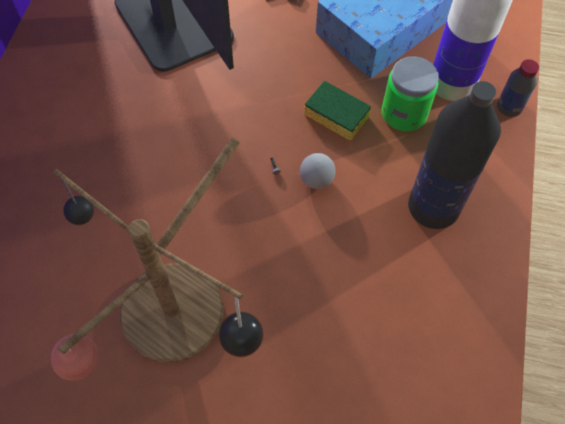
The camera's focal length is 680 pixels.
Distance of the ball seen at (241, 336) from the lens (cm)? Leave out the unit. 83.2
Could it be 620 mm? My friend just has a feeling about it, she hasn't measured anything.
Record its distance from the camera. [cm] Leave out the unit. 83.2
